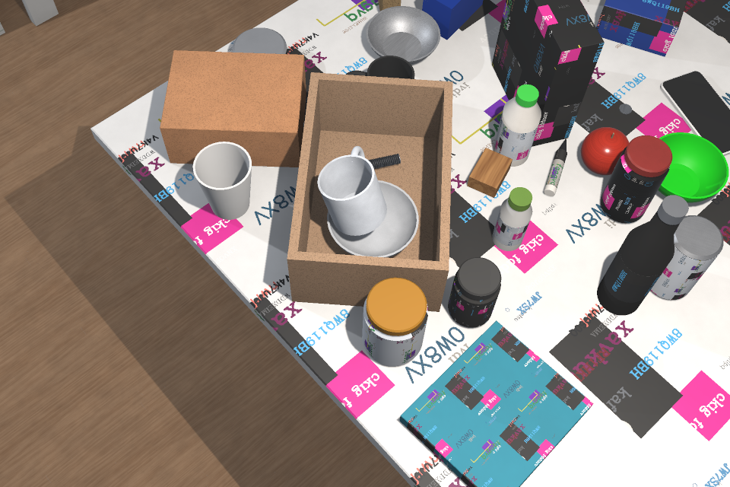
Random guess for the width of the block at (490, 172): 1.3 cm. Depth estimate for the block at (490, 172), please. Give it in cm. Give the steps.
Real size ~ 4.5 cm
Endpoints: (475, 165), (503, 179)
Size in pixels = sqrt((503 - 475)**2 + (179 - 165)**2) = 31 px
Focal length ~ 860 px
Distance = focal length * real size / size in pixels = 860 * 4.5 / 31 = 124.8 cm
